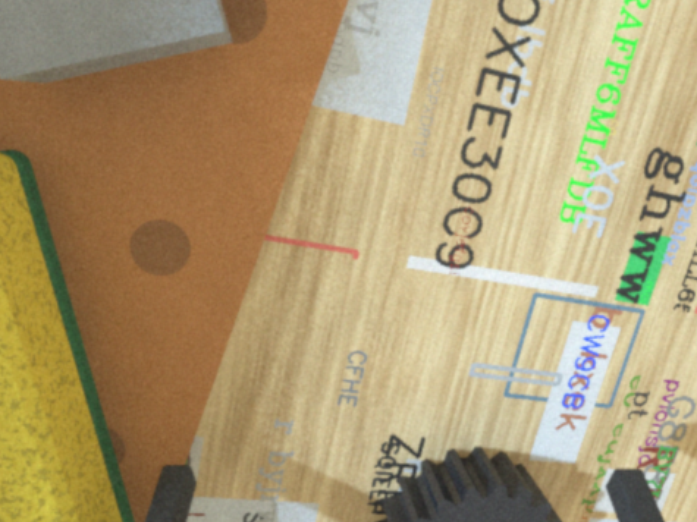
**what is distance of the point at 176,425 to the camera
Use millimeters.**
Approximately 140 millimeters

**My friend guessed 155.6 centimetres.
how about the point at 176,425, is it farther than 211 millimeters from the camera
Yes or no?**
No

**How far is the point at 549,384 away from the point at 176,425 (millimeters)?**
Approximately 105 millimeters

